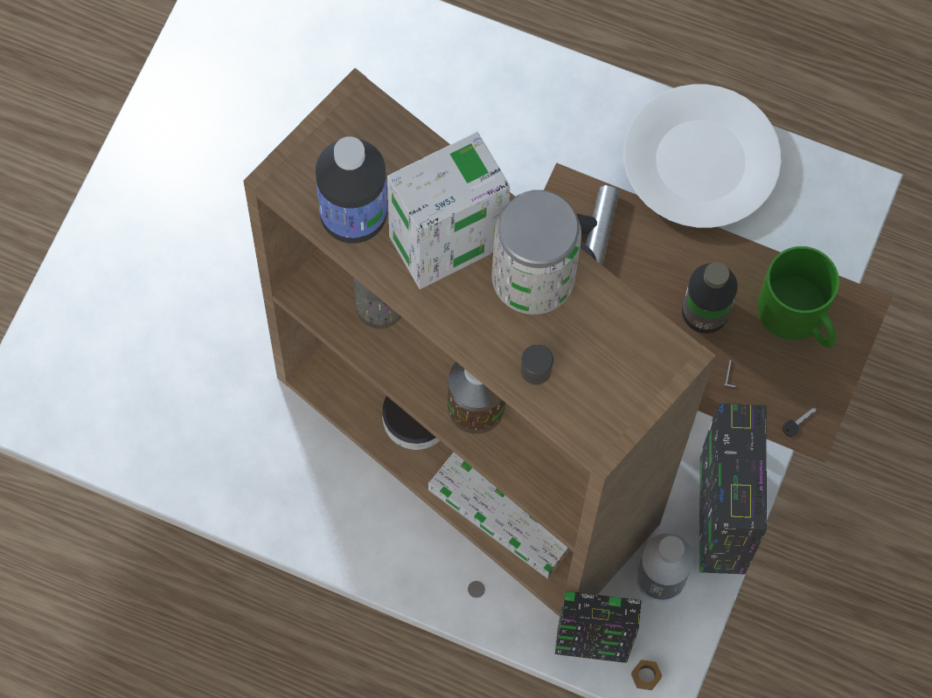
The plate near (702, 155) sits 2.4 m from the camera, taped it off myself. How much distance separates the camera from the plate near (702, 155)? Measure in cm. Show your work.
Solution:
Depth = 240.0 cm (your figure)
So the depth is 240.0 cm.
